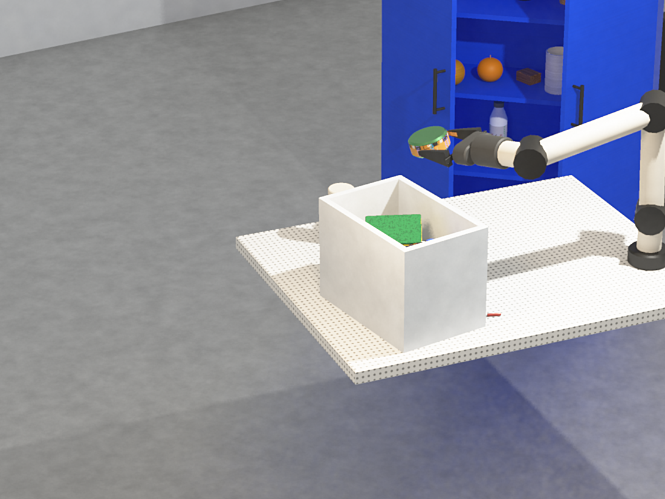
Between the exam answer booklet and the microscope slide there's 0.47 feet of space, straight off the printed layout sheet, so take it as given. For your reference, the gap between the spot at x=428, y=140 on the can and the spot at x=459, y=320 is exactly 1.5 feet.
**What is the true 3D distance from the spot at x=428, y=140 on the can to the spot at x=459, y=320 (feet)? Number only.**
1.5

